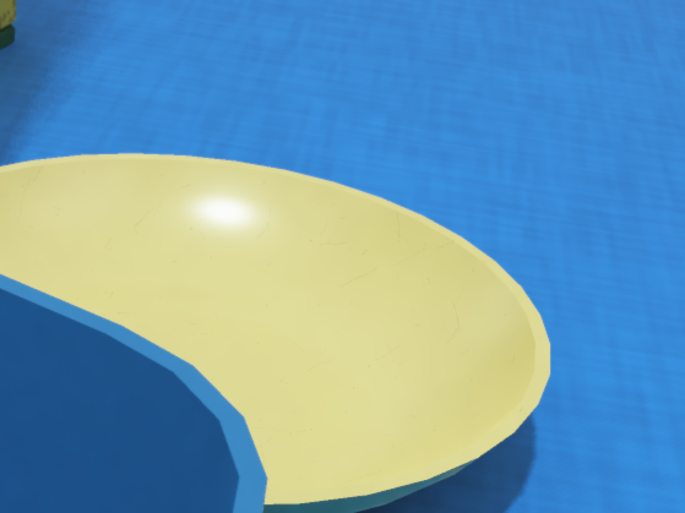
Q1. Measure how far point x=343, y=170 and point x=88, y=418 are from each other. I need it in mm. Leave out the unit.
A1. 237

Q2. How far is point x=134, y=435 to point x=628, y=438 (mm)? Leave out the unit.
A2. 152

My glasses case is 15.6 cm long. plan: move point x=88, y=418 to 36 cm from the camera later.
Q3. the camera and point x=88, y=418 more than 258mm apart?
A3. no

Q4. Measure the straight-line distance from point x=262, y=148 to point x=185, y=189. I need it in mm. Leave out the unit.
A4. 88

